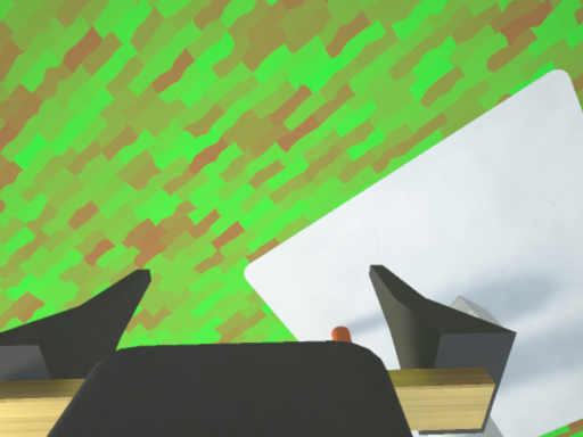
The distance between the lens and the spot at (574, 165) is 10.4 in.
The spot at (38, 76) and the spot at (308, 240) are 9.9 in apart.
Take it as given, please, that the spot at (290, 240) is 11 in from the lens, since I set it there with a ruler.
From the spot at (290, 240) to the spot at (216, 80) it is 5.6 in.
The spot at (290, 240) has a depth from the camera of 11 in.
